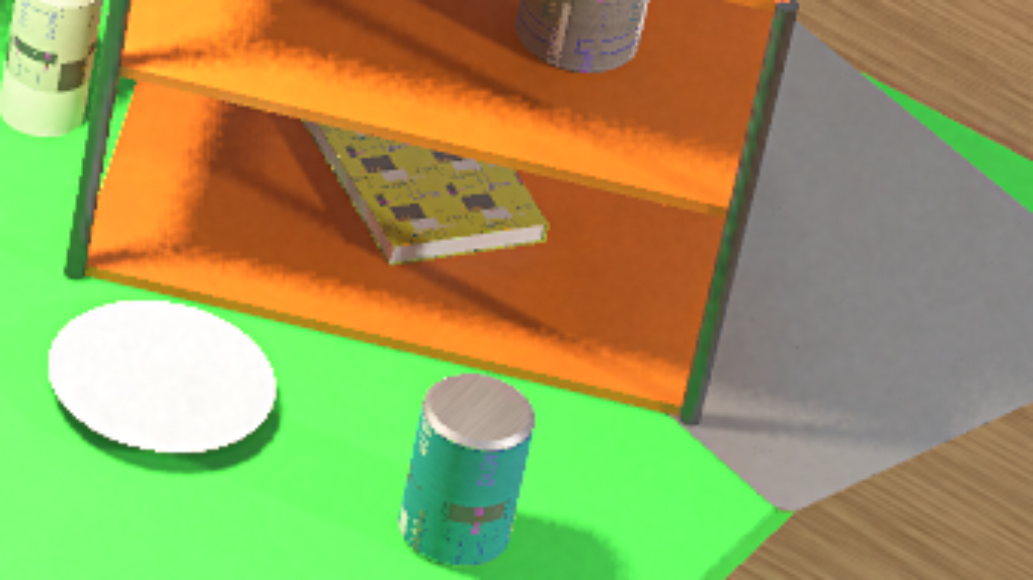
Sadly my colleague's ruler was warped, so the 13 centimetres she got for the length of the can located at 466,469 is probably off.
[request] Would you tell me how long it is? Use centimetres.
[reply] 12 centimetres
